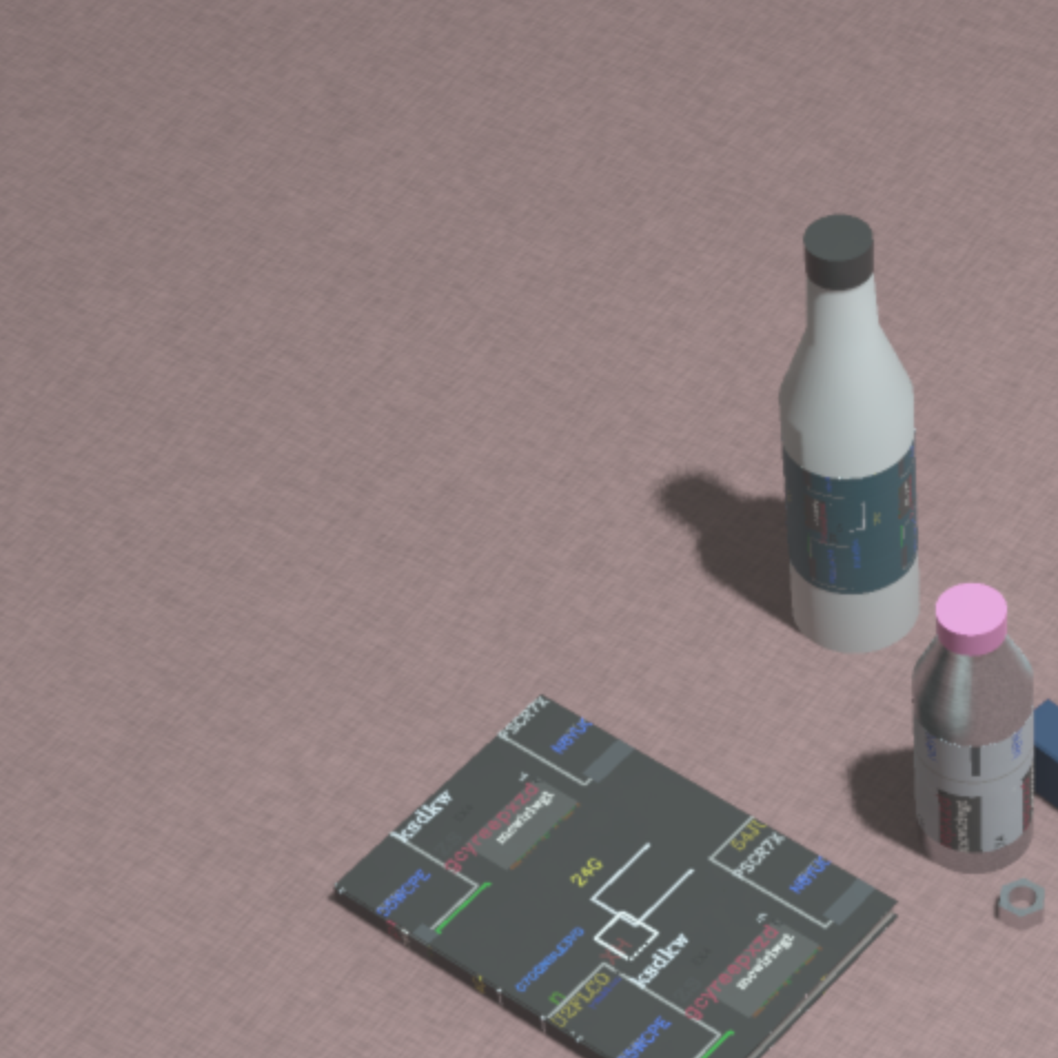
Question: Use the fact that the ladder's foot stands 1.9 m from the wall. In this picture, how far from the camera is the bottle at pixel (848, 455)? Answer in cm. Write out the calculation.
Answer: Actual size ≈ 5.9 cm
Edge pixels: (780, 437), (913, 431)
Size in the image = √((913 − 780)² + (437 − 431)²) = 133 px
Focal length ≈ 4100 px
Distance from the camera = focal length × actual size / size in the image = 4100 × 5.9 / 133 = 181.9 cm
